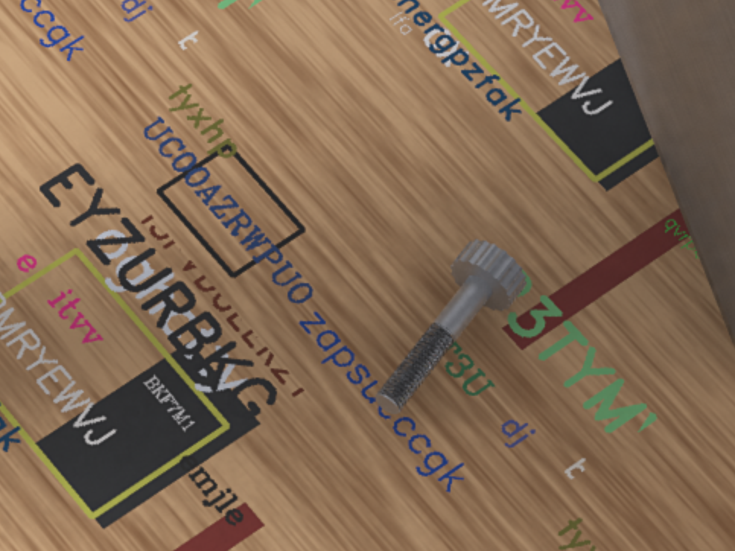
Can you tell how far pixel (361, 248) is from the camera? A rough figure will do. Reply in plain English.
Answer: Pixel (361, 248) sits about 1.3 m away.
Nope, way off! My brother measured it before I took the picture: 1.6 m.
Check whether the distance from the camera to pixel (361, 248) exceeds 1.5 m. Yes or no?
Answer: Yes
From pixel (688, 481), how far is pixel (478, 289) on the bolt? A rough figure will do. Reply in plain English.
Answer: Straight line: 0.1 m.
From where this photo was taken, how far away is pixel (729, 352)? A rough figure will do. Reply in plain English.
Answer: The depth is 1.6 m.
